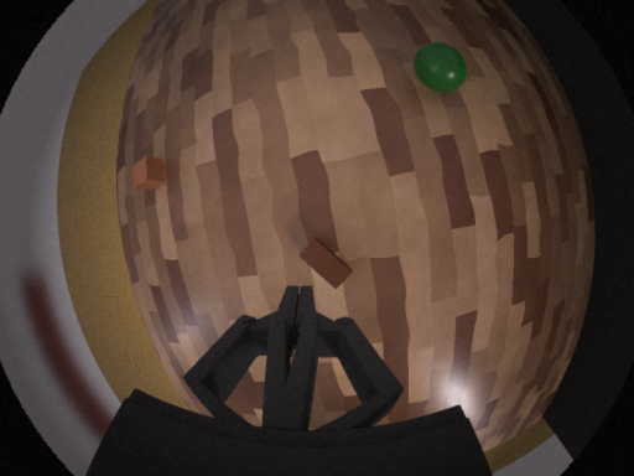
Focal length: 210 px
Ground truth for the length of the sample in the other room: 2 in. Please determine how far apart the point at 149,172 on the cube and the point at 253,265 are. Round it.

7 in

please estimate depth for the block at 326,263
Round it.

7 in

